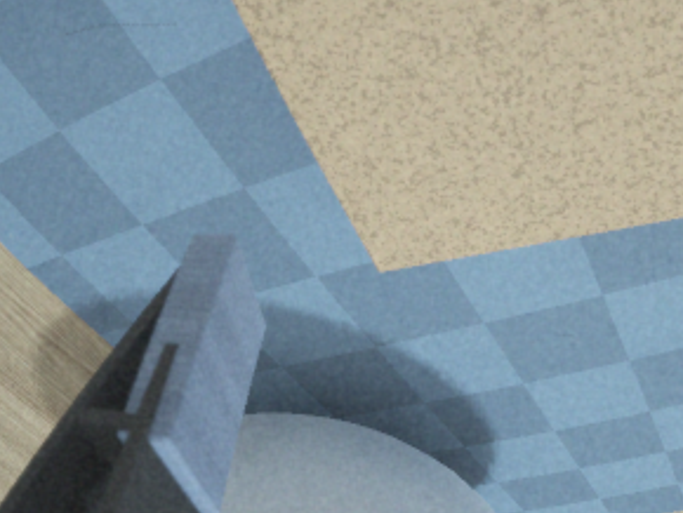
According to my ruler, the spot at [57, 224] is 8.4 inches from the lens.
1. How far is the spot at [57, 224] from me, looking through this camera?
8.4 inches.
